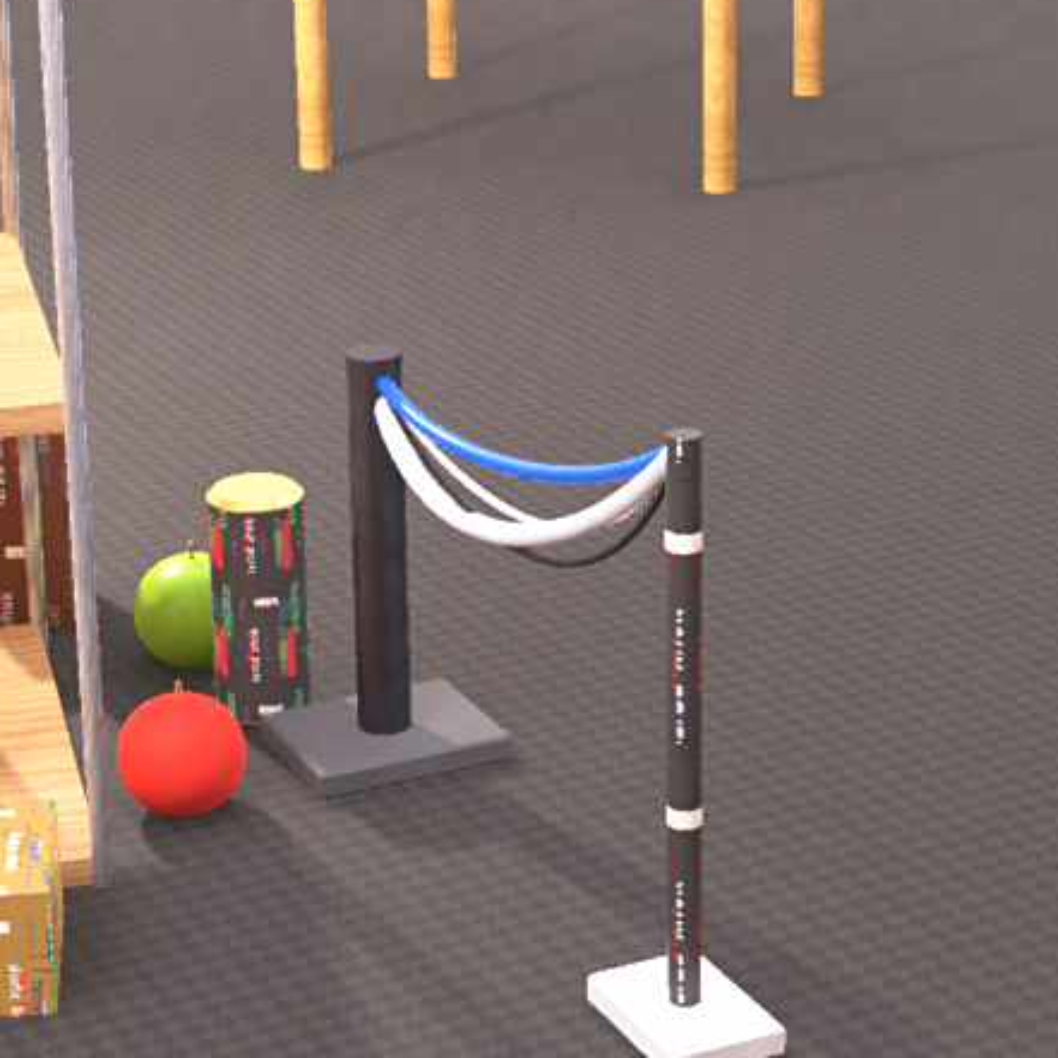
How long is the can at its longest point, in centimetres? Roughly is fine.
13 cm
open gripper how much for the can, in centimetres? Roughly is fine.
5 cm
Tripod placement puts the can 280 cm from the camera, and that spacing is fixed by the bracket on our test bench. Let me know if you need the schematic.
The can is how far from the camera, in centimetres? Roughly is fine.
280 cm
